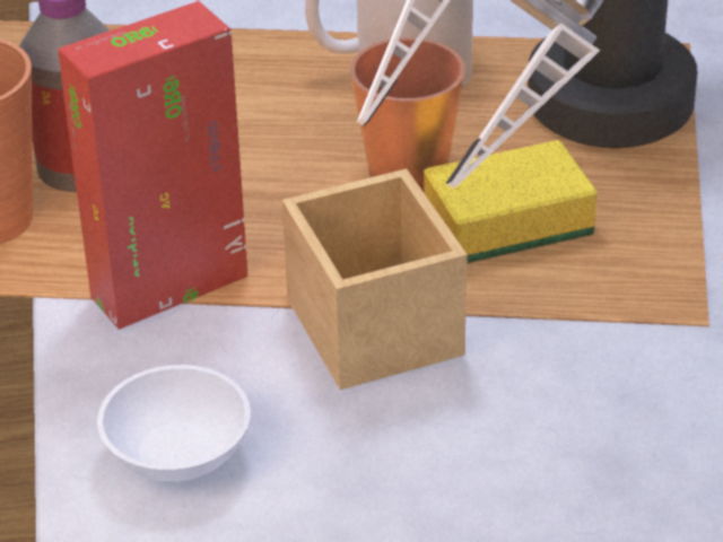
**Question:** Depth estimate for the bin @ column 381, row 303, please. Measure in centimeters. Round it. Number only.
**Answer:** 117

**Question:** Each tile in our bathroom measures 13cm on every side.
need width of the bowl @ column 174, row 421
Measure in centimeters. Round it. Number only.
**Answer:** 8

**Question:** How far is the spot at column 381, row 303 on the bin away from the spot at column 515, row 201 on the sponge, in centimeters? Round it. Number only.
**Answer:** 15

